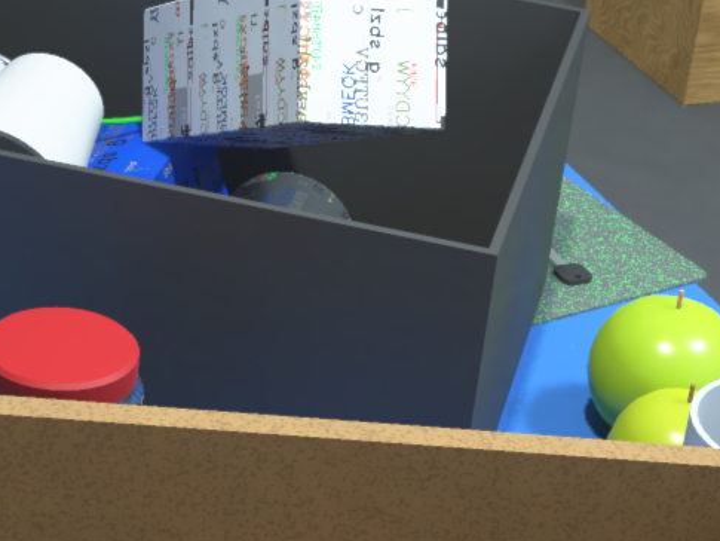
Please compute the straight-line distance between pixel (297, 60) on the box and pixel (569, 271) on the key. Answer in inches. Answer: 13.4 in
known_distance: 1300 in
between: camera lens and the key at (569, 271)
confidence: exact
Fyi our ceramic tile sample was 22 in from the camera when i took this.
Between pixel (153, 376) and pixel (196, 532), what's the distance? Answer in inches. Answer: 7.6 in
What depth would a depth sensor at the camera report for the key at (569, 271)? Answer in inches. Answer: About 52.6 in, going by the photo. Is 1300 in a typo?
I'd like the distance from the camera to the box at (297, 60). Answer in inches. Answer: 41.2 in
